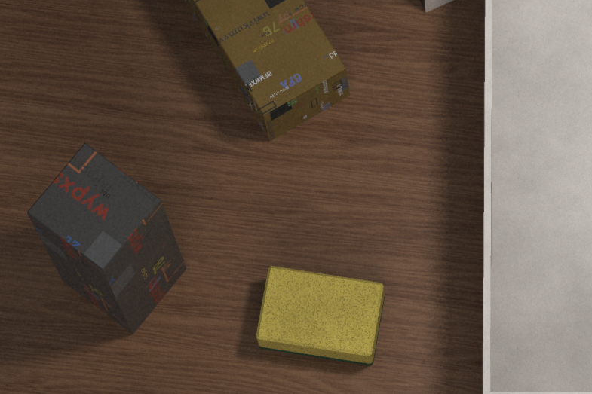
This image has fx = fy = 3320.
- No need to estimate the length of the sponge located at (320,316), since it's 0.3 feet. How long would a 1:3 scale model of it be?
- 0.1 feet
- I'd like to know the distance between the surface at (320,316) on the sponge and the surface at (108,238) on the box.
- 0.7 feet
